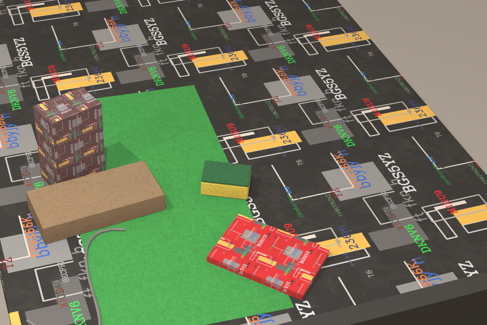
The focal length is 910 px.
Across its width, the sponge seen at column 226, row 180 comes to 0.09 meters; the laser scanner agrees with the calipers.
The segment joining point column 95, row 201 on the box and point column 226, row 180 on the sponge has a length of 0.25 meters.
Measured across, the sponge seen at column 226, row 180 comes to 0.09 meters.
